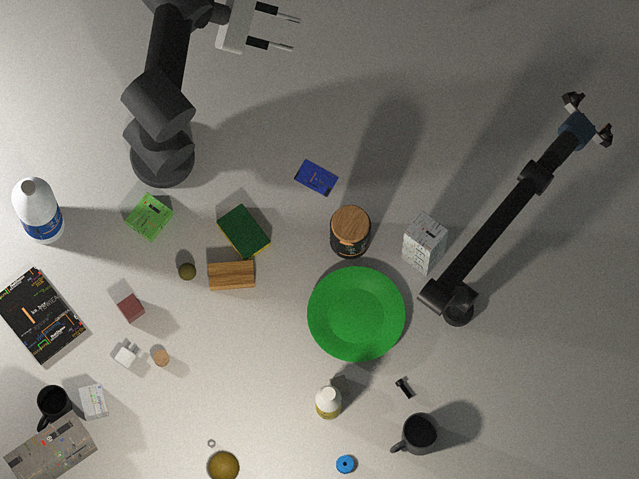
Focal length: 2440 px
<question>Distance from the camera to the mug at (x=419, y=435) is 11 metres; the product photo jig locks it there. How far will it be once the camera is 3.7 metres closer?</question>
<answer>7.3 metres.</answer>
